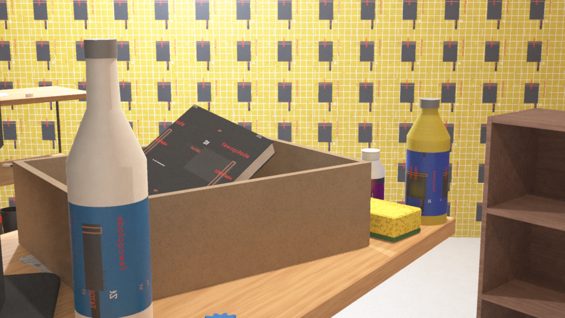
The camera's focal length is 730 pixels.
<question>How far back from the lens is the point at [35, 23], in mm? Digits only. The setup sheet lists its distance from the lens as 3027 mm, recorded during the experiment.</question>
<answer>3027</answer>
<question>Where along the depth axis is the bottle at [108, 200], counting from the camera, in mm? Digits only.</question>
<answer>531</answer>
